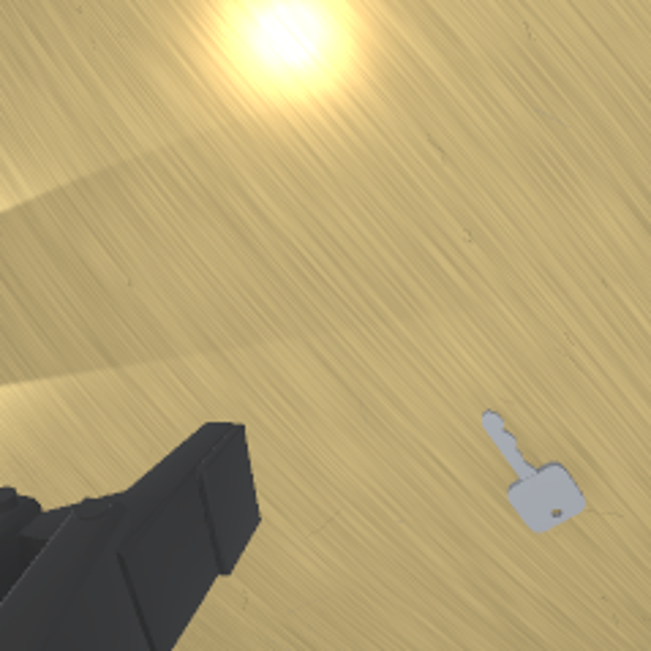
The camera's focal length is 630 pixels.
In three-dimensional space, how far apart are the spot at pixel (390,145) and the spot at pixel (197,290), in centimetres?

8.1

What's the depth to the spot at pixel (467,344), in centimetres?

19.7

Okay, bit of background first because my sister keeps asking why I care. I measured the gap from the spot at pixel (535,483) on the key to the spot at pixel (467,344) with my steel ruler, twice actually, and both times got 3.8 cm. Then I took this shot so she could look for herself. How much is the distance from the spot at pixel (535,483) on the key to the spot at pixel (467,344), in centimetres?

3.8

